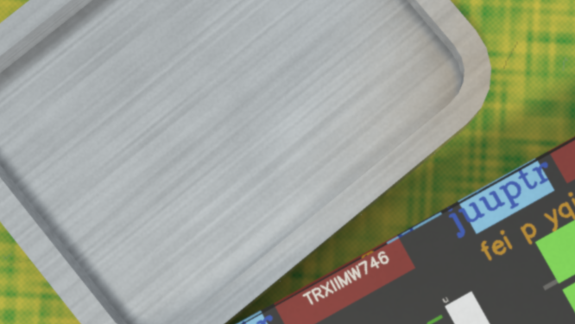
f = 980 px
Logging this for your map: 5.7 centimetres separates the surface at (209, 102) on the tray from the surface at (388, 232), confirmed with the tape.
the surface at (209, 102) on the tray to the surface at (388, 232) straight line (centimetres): 5.7
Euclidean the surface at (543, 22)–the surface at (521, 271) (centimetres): 7.5
